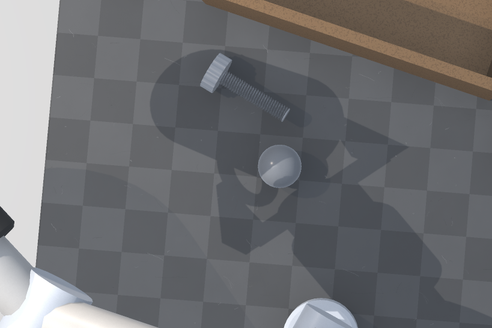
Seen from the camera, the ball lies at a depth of 1.81m.
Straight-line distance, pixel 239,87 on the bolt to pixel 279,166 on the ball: 0.09m.
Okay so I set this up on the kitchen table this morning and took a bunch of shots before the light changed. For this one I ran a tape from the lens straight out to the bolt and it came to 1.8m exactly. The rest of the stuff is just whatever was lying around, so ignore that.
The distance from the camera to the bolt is 1.8m.
